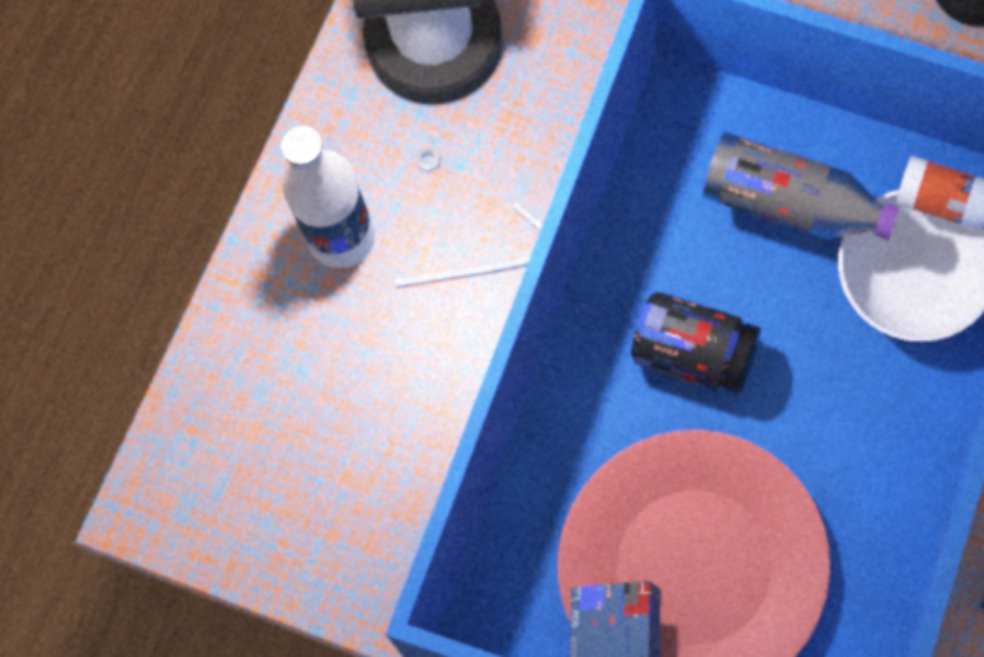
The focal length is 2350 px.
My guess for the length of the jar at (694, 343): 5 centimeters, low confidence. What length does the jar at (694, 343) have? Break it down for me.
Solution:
Depth: about 198.2 cm
Endpoints: (639, 324), (752, 362)
Size in pixels = sqrt((752 - 639)^2 + (362 - 324)^2) = 119 px
Actual size = depth * size in pixels / focal length = 198.2 * 119 / 2350 = 10.0 cm
